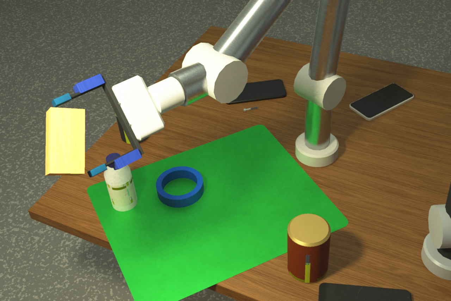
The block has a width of 5.1 centimeters.
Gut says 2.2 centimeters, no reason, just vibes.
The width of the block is 5.1 centimeters.
